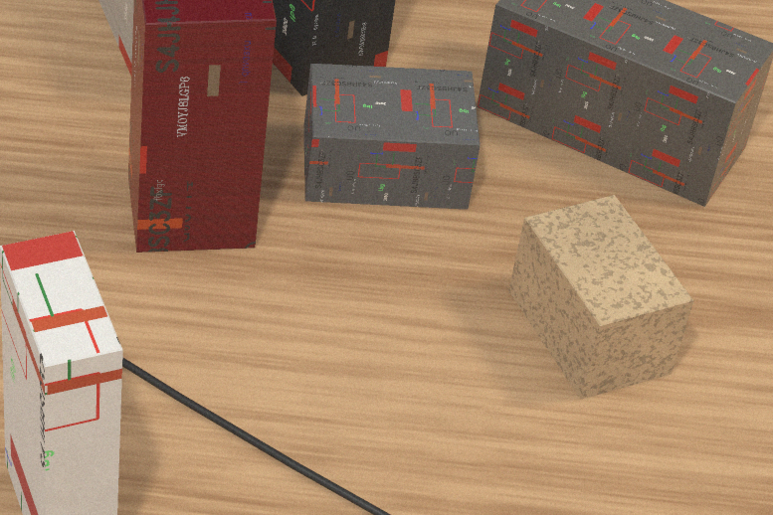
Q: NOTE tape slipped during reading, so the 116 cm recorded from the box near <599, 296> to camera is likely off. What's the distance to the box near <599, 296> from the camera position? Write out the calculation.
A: True size ≈ 8.3 cm
Opposite edges: (539, 334), (659, 255)
Size in pixels = √((659 − 539)² + (334 − 255)²) = 144 px
Focal length ≈ 2110 px
Distance = focal length × true size / size in pixels = 2110 × 8.3 / 144 = 121.6 cm
